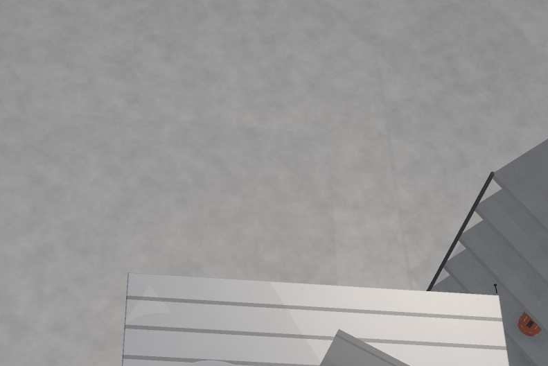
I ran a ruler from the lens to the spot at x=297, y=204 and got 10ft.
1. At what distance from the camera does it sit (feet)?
10ft
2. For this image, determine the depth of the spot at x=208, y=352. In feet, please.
around 6.2ft
